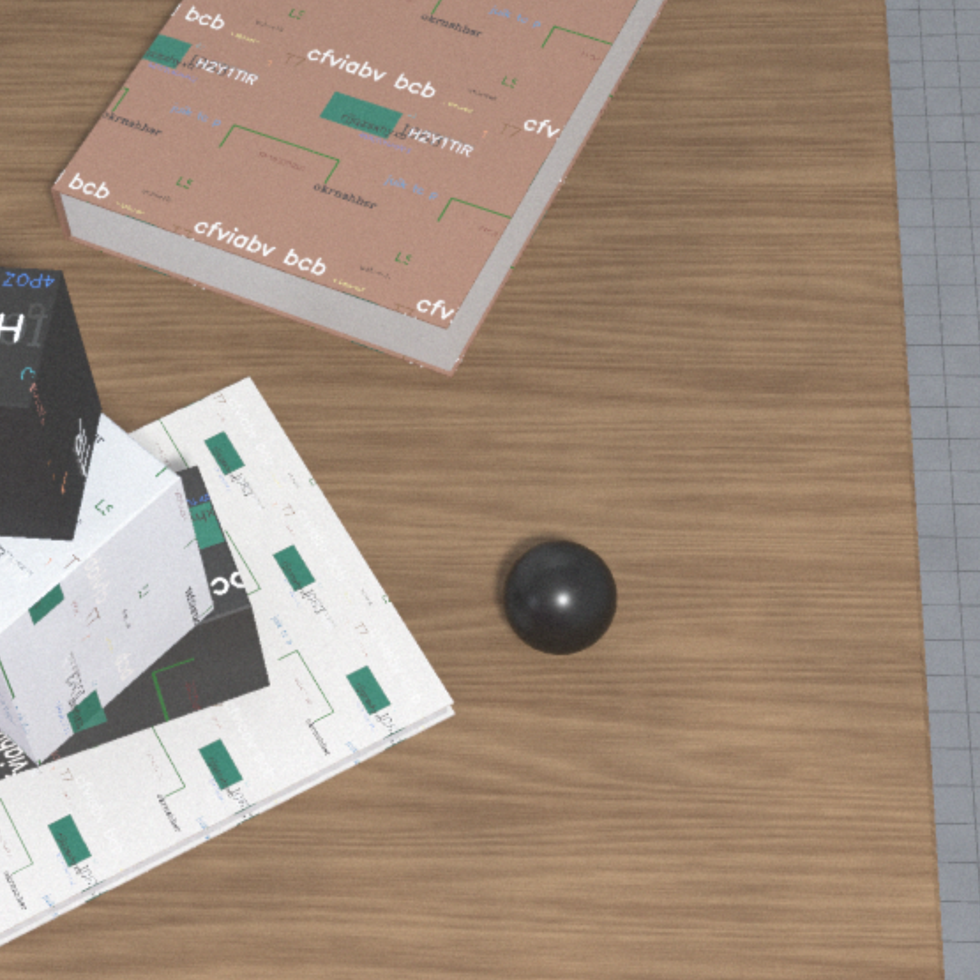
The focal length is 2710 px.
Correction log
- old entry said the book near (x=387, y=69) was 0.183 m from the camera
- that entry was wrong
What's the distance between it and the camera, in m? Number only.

1.065

